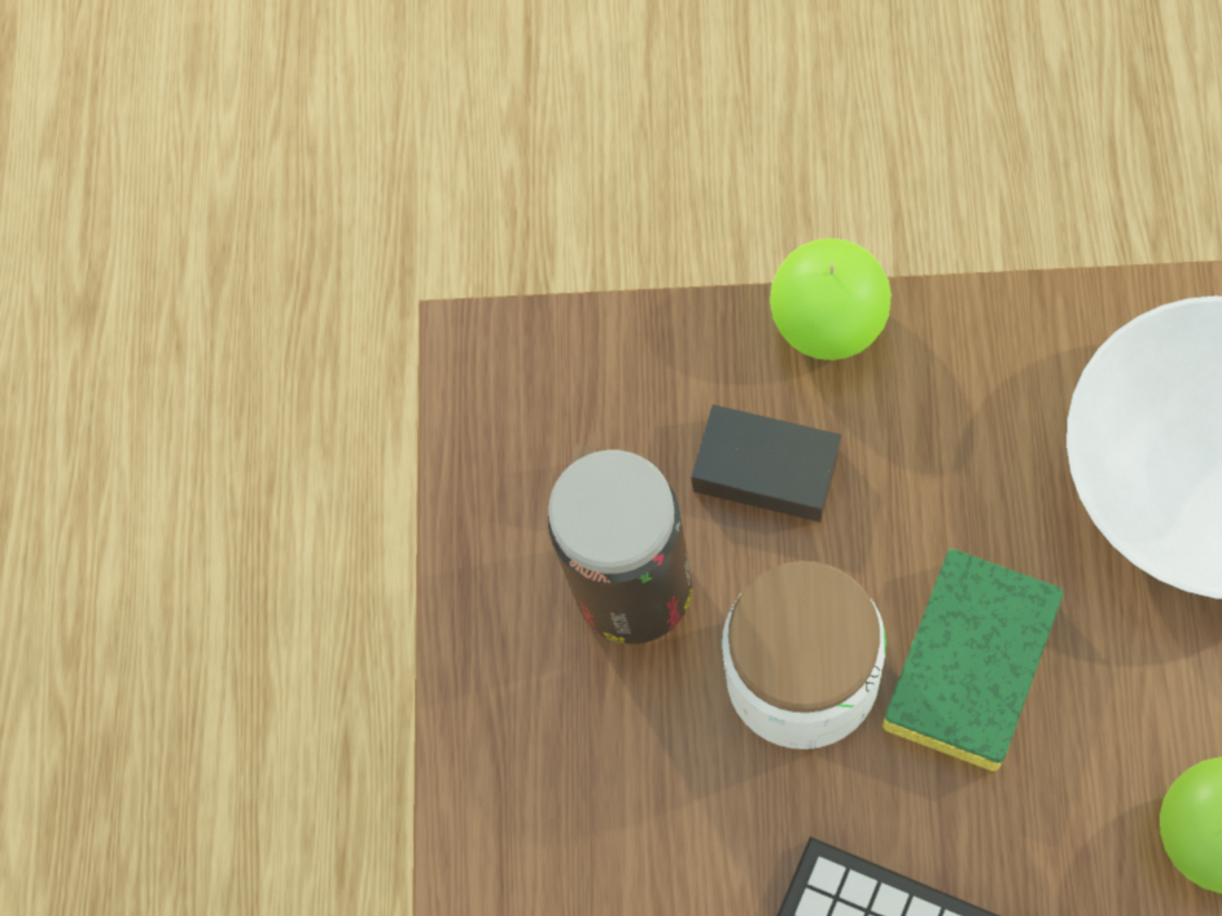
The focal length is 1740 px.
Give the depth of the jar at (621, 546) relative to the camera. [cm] around 89 cm
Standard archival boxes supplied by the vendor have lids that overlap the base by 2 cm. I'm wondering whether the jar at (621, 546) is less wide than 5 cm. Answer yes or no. no
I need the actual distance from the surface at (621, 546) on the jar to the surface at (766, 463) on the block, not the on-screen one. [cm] around 17 cm
